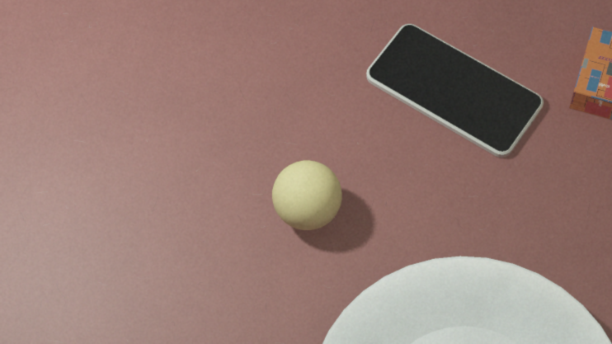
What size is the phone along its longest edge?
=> 146 mm
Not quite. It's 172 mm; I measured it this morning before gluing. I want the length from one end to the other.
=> 172 mm
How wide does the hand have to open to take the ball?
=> 65 mm
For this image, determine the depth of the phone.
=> 1363 mm
